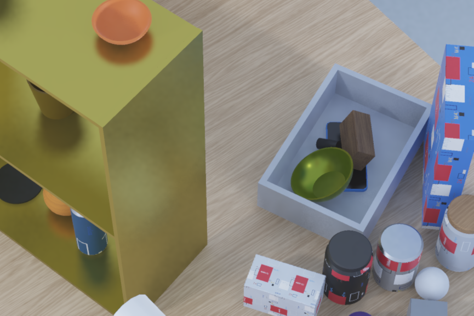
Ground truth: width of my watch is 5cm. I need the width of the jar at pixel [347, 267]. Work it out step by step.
Depth ~ 200.0 cm
Endpoints: (324, 263), (370, 272)
Size in the image = sqrt((370 - 324)**2 + (272 - 263)**2) = 47 px
Focal length ~ 1230 px
Real size = depth * size in the image / focal length = 200.0 * 47 / 1230 = 7.6 cm
